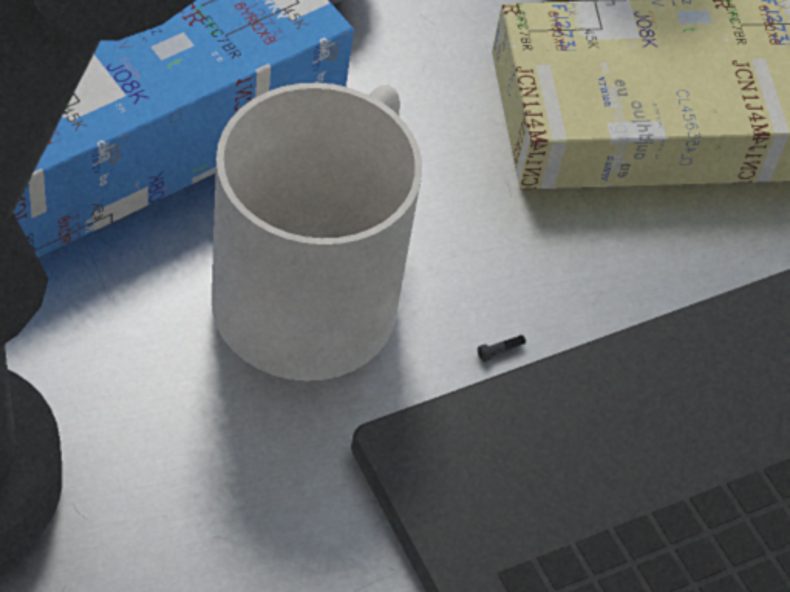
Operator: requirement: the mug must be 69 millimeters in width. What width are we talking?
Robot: 86 millimeters
